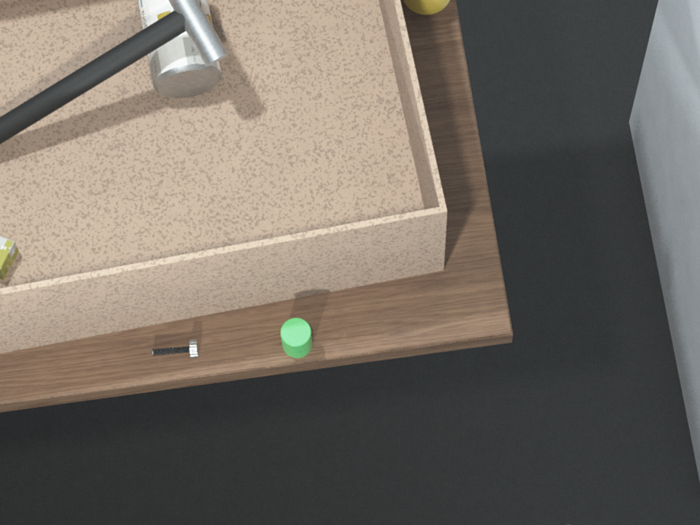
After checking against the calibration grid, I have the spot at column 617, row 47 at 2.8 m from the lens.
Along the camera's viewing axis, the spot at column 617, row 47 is 2.8 m out.
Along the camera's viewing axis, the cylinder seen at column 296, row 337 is 1.91 m out.
